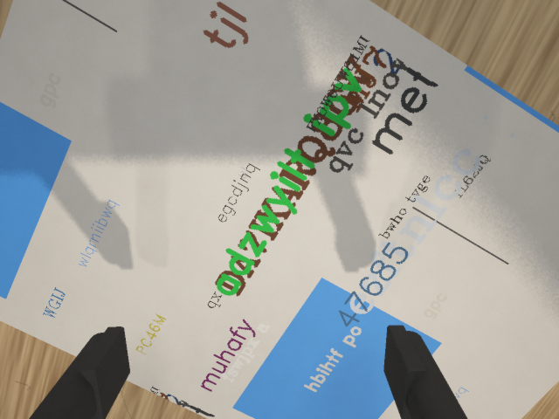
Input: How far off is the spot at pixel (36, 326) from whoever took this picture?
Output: approx. 19.6 cm
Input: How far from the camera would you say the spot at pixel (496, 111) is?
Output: approx. 15.9 cm
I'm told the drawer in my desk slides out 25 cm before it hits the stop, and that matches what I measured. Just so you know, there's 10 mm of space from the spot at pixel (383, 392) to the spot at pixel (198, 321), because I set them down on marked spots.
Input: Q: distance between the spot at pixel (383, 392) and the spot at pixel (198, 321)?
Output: I think there's been a mix-up: it looks like 10.2 cm, not 10 mm.
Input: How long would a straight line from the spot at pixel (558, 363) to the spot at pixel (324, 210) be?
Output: approx. 14.1 cm
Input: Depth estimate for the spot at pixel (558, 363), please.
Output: approx. 19.4 cm
